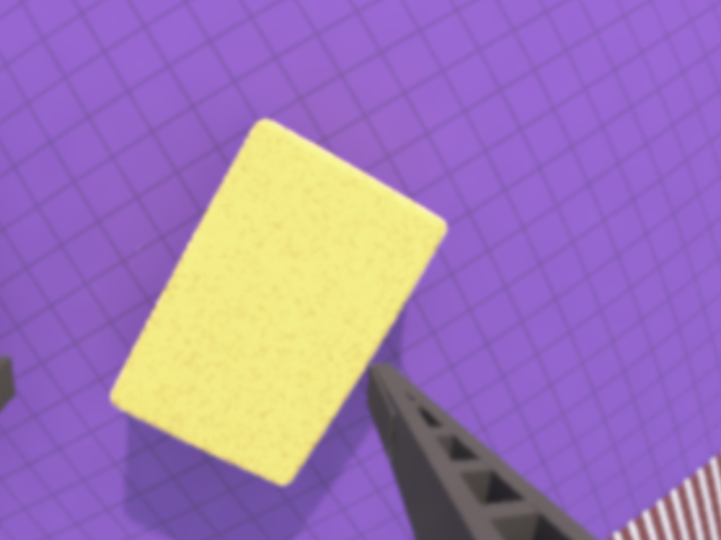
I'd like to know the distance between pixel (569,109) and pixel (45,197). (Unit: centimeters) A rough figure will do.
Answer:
20 centimeters
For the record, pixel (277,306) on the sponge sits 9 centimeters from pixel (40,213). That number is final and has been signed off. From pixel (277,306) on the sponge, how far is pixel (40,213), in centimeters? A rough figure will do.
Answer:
9 centimeters
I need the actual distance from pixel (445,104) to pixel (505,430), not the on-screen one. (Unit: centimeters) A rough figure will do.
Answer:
13 centimeters
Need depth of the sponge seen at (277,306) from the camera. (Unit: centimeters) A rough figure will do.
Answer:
17 centimeters
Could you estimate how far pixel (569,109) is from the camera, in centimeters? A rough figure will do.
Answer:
22 centimeters
